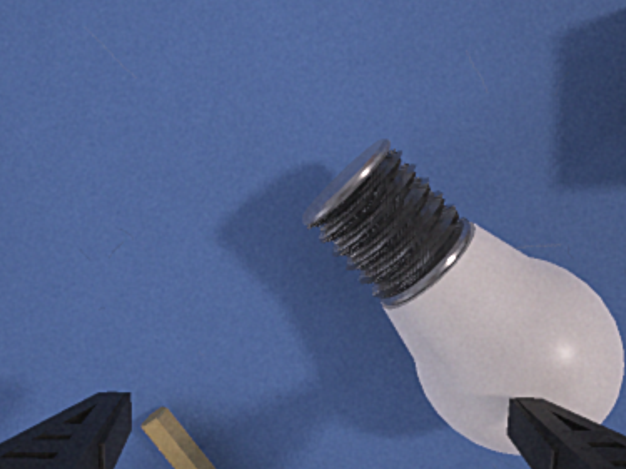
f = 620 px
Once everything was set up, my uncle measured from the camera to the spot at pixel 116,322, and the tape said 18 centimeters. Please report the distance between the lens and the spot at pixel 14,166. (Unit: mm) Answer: 172 mm from the camera.
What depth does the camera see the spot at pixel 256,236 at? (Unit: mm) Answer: 177 mm.
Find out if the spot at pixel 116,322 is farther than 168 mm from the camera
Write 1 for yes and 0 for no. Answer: 1
